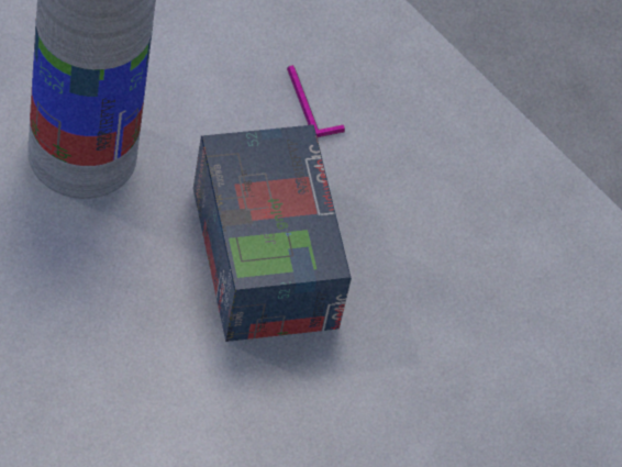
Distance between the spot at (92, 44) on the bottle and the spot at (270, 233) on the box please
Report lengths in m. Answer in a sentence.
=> The direct distance between the spot at (92, 44) on the bottle and the spot at (270, 233) on the box works out to 0.18 meters.
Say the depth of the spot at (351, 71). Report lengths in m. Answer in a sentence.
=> The spot at (351, 71) has a depth from the camera of 2.08 meters.
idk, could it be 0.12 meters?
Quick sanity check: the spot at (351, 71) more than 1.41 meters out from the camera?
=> yes
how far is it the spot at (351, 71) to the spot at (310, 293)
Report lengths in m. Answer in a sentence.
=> The segment joining the spot at (351, 71) and the spot at (310, 293) has a length of 0.23 meters.
